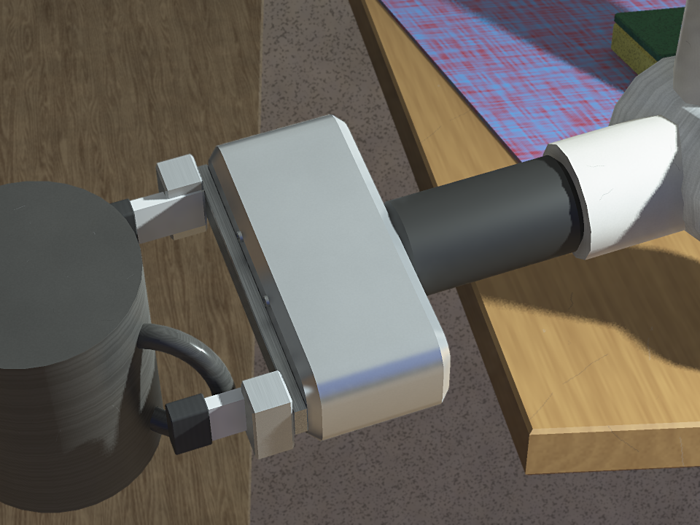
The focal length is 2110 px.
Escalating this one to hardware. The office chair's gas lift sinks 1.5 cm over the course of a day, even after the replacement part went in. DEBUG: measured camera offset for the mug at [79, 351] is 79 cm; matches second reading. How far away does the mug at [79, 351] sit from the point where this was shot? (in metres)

The camera is 0.79 m from the mug at [79, 351].

